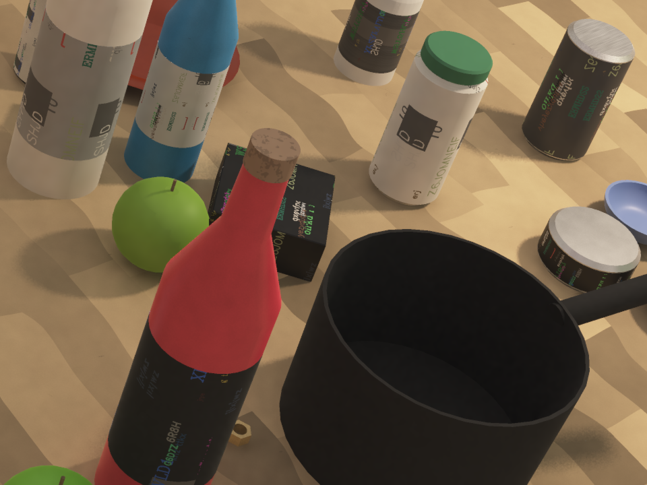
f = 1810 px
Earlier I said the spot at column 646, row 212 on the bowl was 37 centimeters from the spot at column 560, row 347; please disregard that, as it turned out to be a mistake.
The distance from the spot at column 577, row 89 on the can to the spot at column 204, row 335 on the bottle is 66.7 centimeters.
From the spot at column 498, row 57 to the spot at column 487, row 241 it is 31 centimeters.
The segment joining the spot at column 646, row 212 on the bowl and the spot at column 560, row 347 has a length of 37.4 centimeters.
